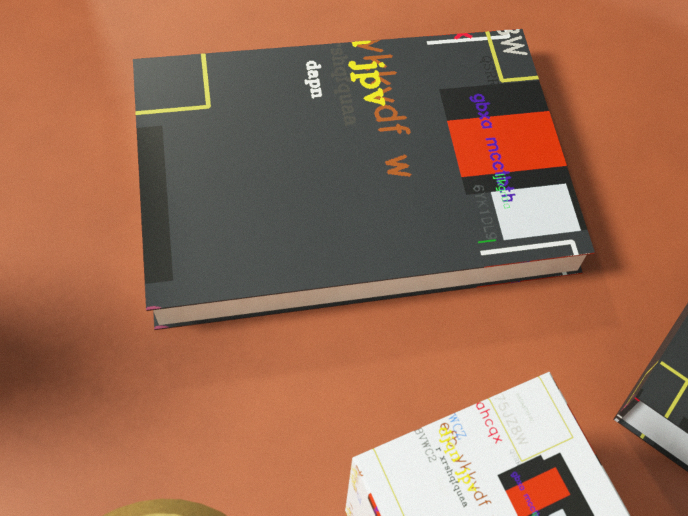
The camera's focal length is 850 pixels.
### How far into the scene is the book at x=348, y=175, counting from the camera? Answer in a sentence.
The camera is 36.3 centimetres from the book at x=348, y=175.

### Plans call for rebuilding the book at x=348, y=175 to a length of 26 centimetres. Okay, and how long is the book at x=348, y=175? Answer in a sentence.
My estimate is 18.2 centimetres.

